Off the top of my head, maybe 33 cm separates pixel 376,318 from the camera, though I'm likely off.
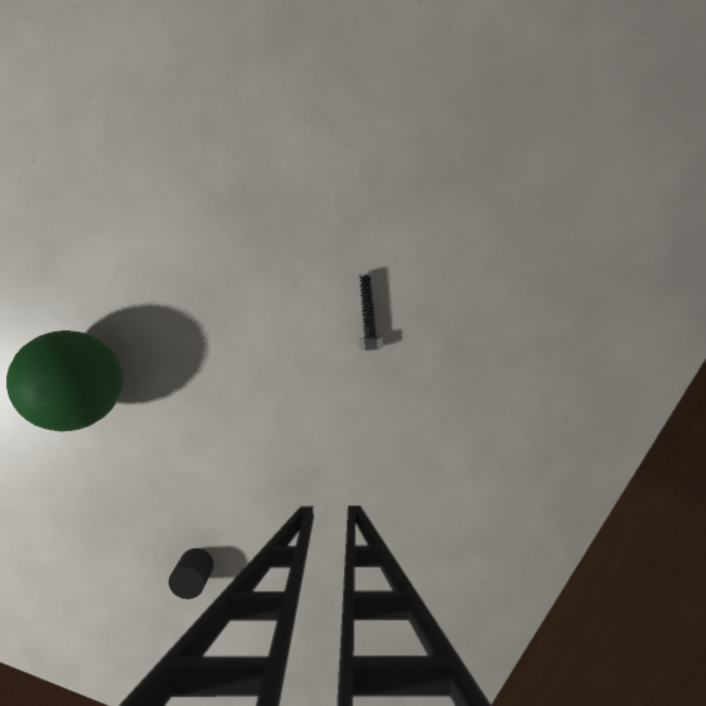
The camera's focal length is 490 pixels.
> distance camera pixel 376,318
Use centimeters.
~29.6 cm.
